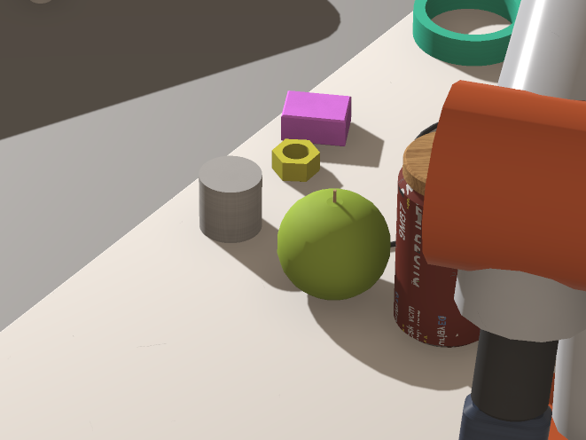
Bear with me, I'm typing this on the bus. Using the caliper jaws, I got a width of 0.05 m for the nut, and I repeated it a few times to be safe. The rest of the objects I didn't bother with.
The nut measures 0.05 m across.
